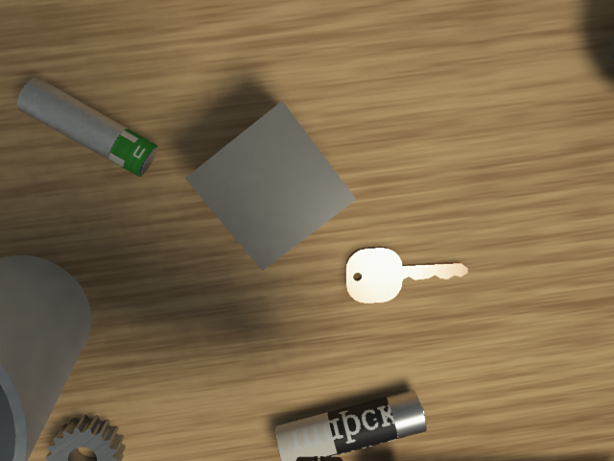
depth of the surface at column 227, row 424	22.8 cm
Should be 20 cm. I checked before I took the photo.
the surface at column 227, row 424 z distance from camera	20 cm
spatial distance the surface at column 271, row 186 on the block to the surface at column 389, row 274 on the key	6.7 cm
